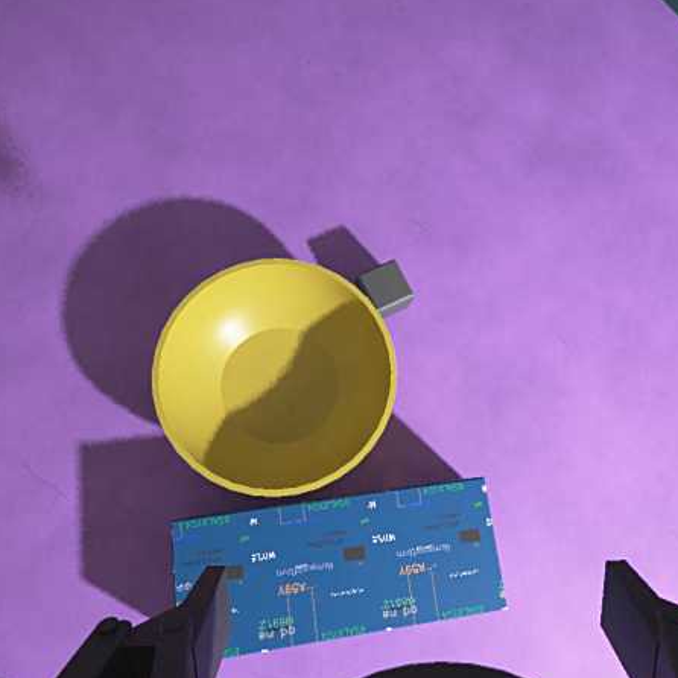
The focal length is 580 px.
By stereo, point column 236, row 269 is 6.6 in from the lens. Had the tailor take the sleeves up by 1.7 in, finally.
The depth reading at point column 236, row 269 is 6.6 in.
